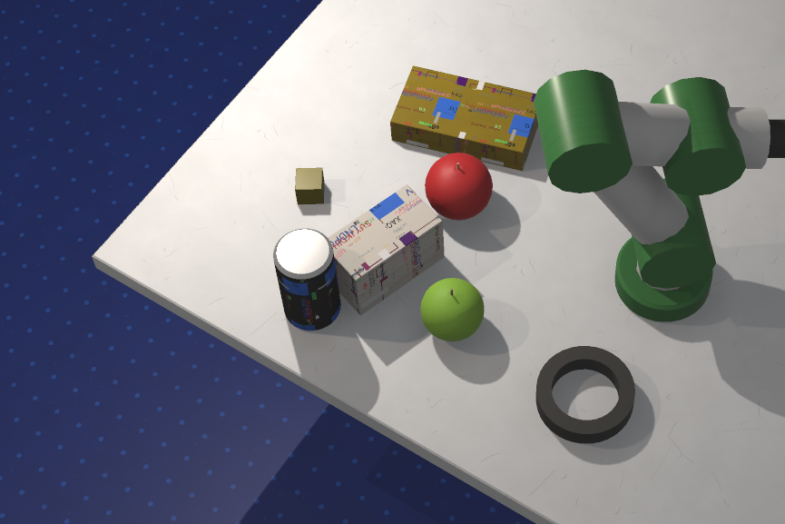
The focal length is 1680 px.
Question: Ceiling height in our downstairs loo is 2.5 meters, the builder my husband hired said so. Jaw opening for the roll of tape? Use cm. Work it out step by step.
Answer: Depth ≈ 185.4 cm
Endpoints: (536, 395), (634, 395)
Size in the image = 634 - 536 = 98 px
Actual size = depth · size in the image / focal length = 185.4 · 98 / 1680 = 10.8 cm
